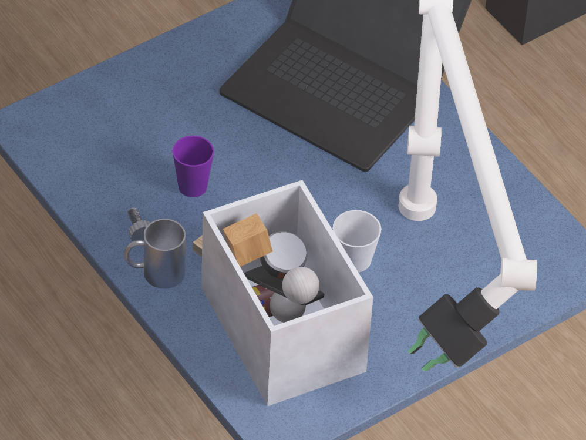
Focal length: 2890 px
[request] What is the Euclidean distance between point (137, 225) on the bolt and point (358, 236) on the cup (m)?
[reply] 0.42 metres
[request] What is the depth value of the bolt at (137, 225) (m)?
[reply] 5.46 metres
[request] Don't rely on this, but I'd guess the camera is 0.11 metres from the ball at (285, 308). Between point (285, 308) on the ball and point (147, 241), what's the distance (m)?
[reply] 0.29 metres
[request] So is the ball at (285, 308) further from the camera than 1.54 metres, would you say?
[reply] Yes
